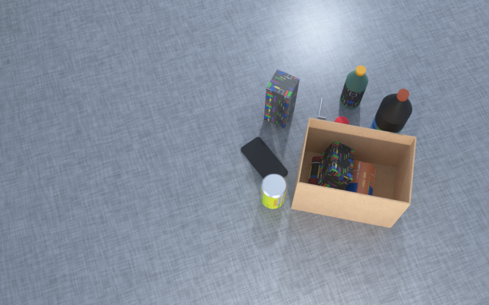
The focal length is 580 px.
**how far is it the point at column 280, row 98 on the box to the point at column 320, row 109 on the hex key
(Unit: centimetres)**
23 cm

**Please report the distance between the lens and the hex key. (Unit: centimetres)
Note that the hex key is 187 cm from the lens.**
187 cm

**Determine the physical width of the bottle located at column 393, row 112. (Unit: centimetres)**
9 cm

